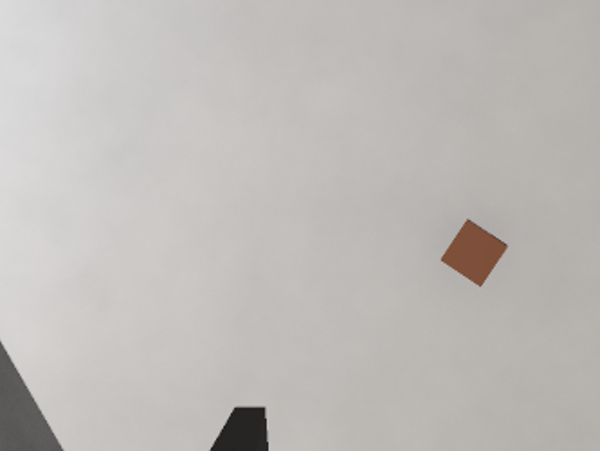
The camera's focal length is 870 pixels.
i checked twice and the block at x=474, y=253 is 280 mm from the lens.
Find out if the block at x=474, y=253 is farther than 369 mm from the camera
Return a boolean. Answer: False
